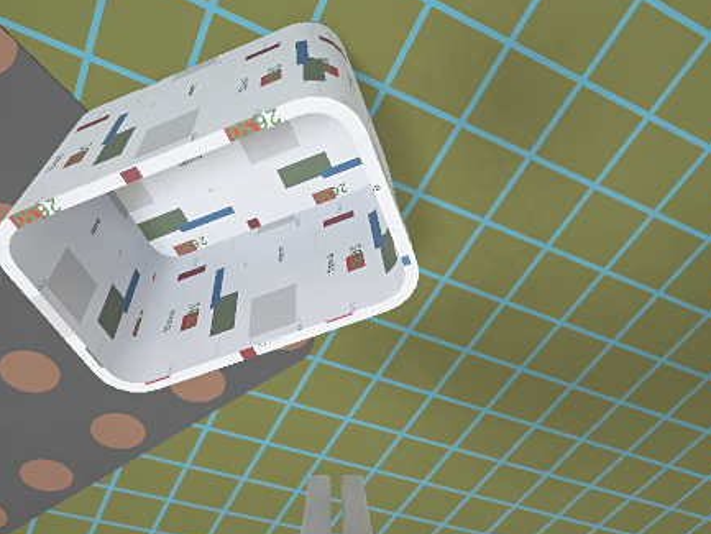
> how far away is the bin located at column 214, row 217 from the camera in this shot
Roughly 0.258 metres
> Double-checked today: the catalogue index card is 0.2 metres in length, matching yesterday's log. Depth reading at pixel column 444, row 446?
Roughly 0.365 metres
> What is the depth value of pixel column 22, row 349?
Roughly 0.293 metres
